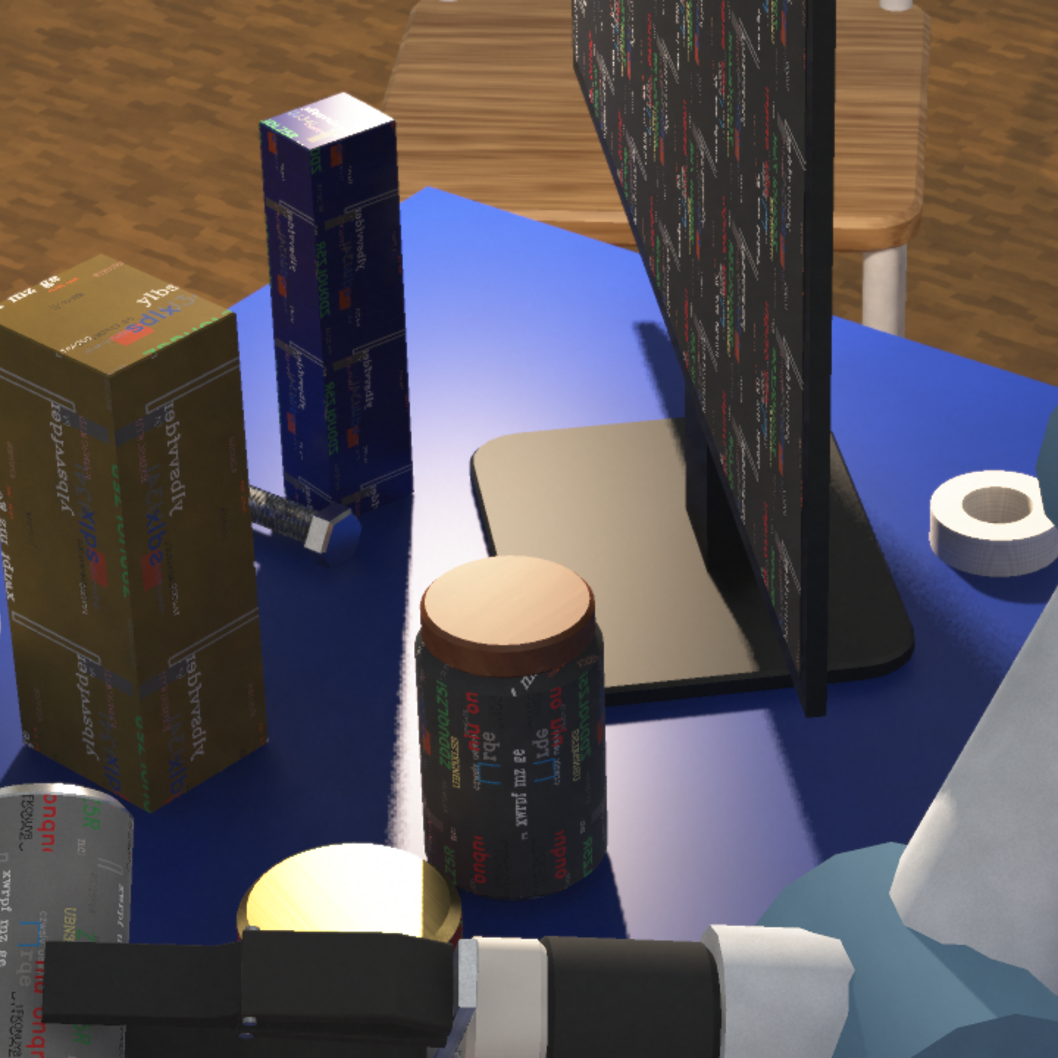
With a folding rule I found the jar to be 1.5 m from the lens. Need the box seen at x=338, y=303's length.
The true length of the box seen at x=338, y=303, not its pixel size, is 0.19 m.
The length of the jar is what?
The true length of the jar, not its pixel size, is 0.13 m.
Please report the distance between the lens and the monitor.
The monitor sits 1.5 m from the camera.
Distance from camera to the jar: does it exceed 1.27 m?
yes
